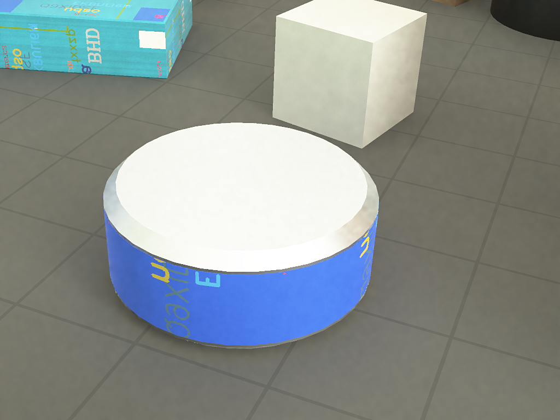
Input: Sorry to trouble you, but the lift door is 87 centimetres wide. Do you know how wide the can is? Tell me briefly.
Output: Maybe 8 centimetres.
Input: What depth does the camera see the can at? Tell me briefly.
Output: Depth: 22 centimetres.
